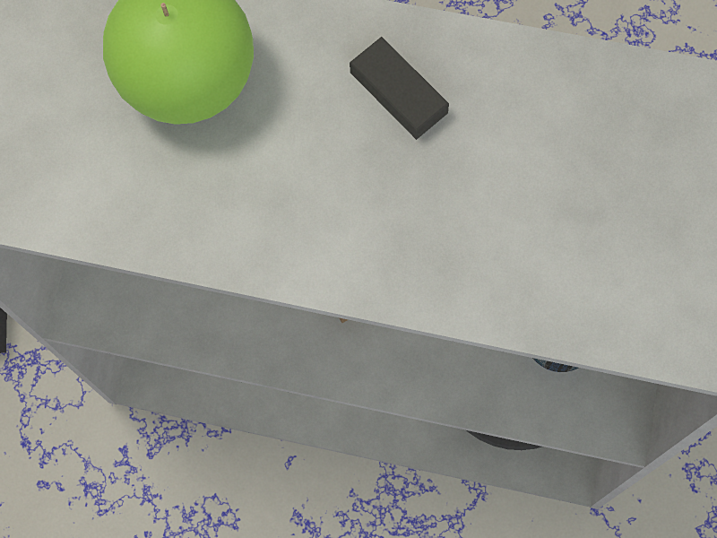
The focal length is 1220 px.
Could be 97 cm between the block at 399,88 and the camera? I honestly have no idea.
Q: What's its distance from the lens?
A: 70 cm
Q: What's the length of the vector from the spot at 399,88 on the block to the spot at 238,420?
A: 56 cm
